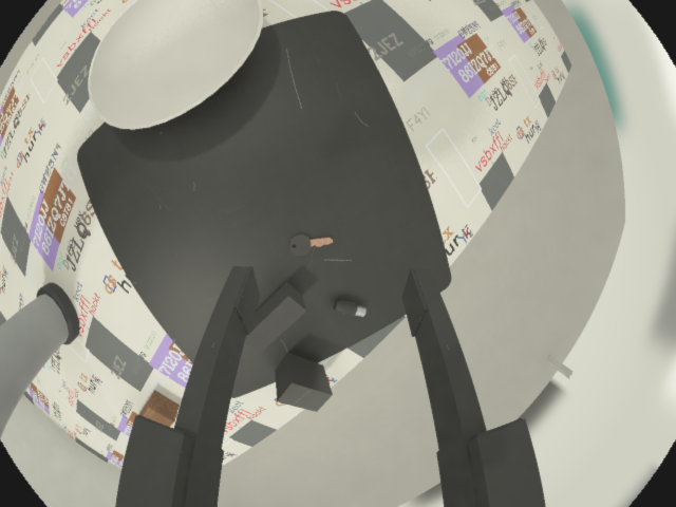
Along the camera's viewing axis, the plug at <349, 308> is 250 millimetres out.
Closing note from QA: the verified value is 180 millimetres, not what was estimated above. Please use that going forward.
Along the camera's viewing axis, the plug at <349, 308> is 180 millimetres out.
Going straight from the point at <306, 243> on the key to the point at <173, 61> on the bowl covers 174 millimetres.
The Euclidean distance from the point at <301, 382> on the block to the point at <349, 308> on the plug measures 68 millimetres.
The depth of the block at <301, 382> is 161 millimetres.
